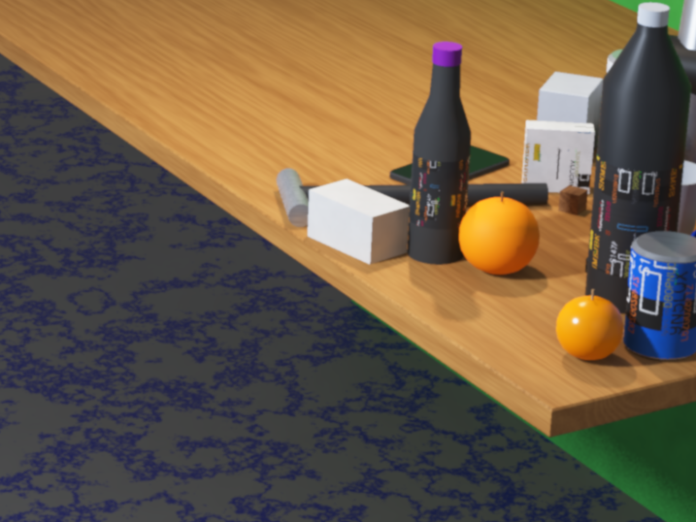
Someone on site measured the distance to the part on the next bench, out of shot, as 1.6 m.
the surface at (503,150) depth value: 2.92 m
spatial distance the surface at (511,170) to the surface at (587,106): 0.12 m
